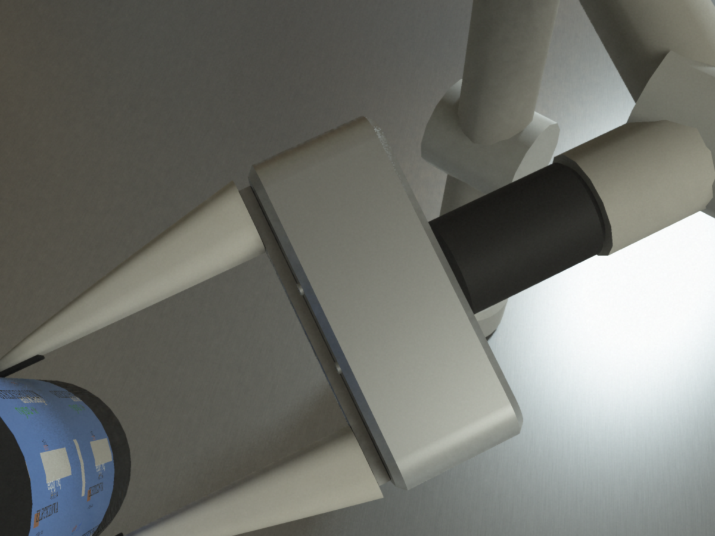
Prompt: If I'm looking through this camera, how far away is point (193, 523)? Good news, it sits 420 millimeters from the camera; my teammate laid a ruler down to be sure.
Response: 420 millimeters

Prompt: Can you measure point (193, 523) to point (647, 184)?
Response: 267 millimeters

